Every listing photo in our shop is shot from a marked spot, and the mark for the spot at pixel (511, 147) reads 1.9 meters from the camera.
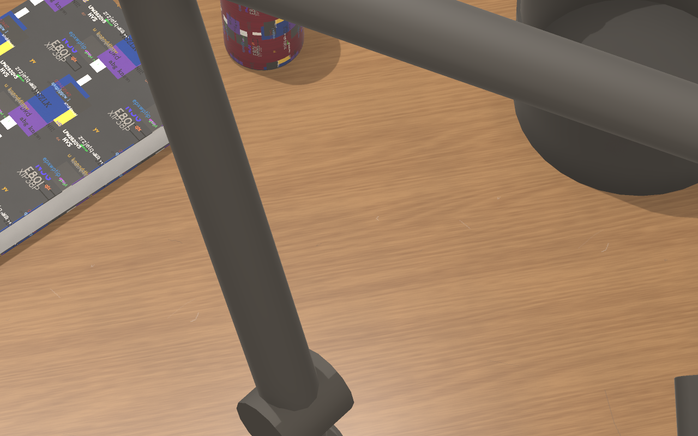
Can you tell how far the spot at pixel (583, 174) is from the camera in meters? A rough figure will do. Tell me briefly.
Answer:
1.9 meters from the camera.
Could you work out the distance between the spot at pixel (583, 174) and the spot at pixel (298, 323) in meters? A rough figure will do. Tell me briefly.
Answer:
It comes to 0.4 meters.
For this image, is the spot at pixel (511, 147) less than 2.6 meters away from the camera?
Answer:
Yes
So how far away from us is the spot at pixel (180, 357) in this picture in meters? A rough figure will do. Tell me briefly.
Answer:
1.8 meters.
